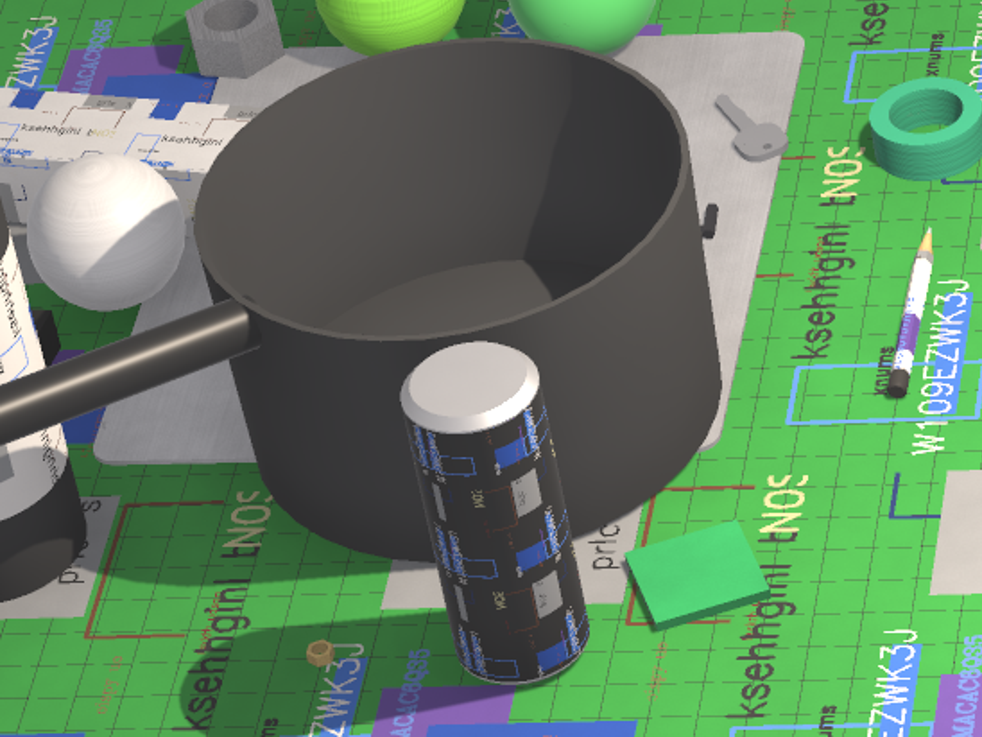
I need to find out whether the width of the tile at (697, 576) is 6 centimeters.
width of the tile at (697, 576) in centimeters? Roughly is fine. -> 5 centimeters or so.
